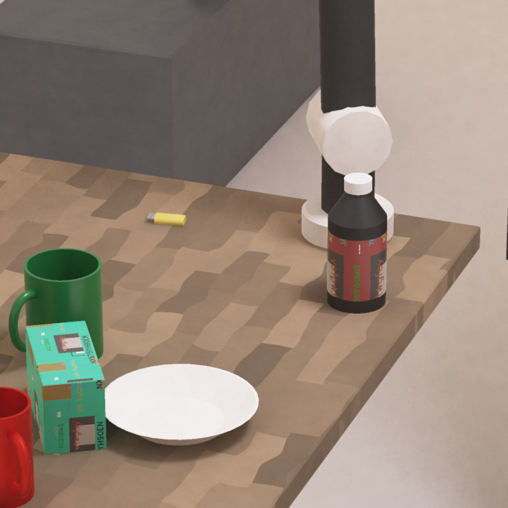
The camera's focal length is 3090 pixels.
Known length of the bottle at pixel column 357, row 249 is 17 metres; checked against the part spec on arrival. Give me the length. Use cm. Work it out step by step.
17 metres can't be right, so I'll go by the picture.
Distance from the camera ≈ 333.9 cm
Endpoints: (356, 313), (358, 173)
Span in the image = √((358 - 356)² + (313 - 173)²) = 140 px
Real span = distance from the camera · span in the image / focal length = 333.9 · 140 / 3090 = 15.1 cm
